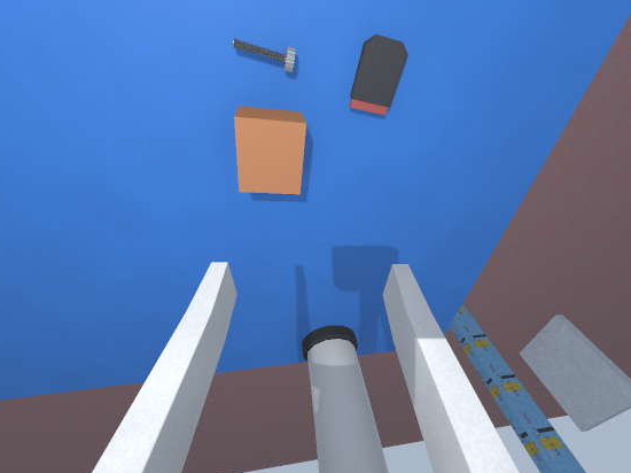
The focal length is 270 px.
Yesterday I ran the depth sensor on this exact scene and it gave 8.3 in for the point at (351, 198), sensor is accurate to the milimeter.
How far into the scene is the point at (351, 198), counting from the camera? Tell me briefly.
8.3 in.
